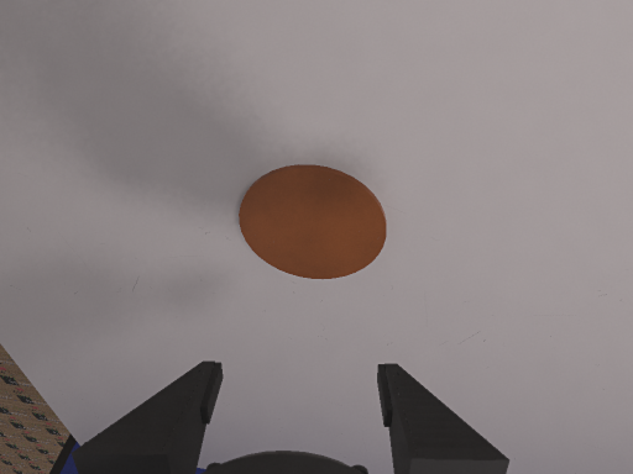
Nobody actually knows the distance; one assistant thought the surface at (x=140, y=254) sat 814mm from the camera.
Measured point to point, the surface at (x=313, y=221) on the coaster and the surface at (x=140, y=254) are 135mm apart.
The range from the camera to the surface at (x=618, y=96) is 190mm.
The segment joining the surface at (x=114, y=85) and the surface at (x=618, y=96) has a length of 238mm.
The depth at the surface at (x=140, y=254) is 308mm.
